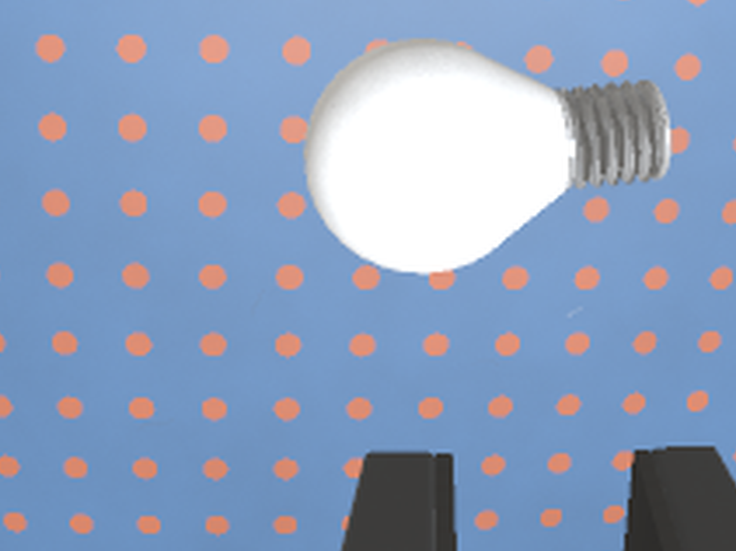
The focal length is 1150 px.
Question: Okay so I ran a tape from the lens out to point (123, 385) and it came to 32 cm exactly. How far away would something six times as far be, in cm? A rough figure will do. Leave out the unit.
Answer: 192

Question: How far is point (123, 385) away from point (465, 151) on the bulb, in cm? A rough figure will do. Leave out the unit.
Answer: 13

